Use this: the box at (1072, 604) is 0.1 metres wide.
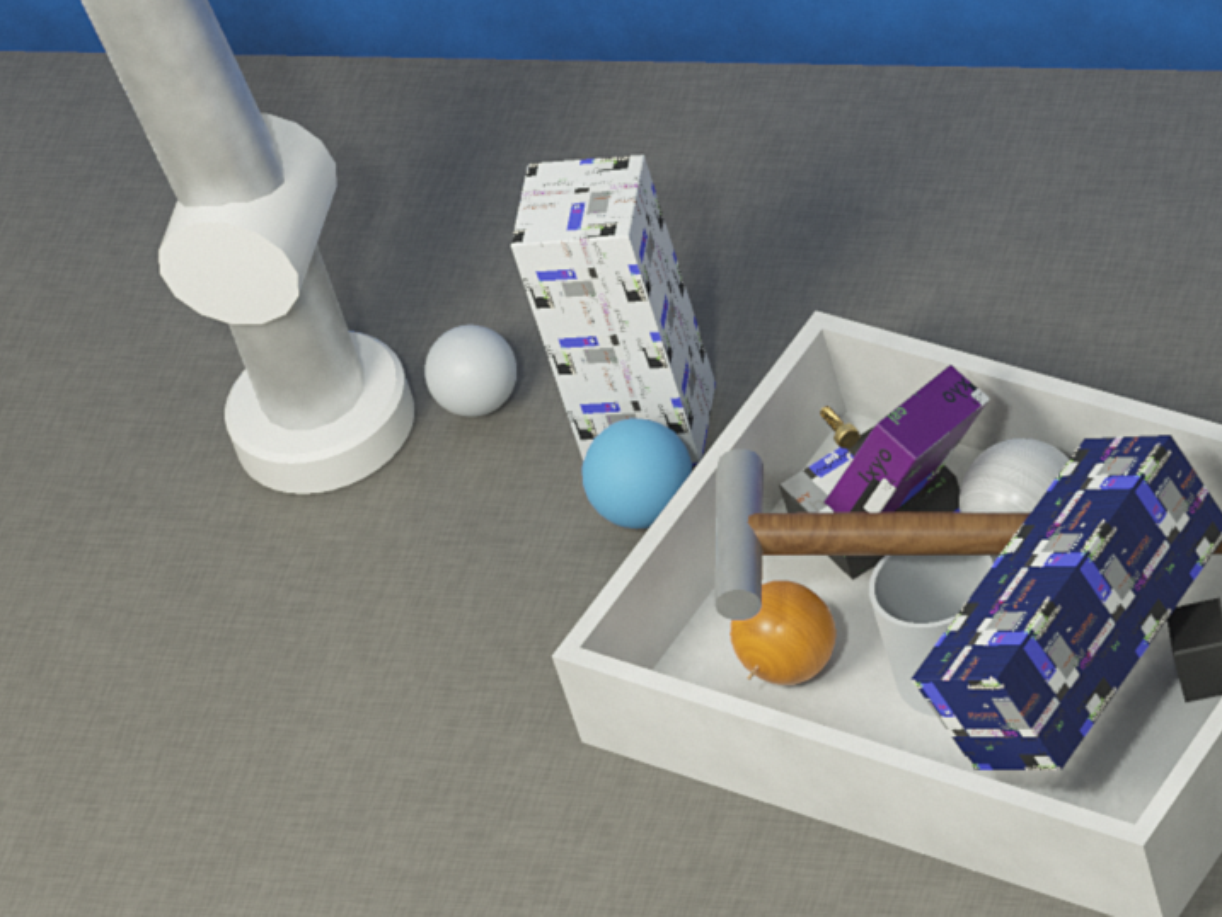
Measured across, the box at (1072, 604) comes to 0.1 metres.
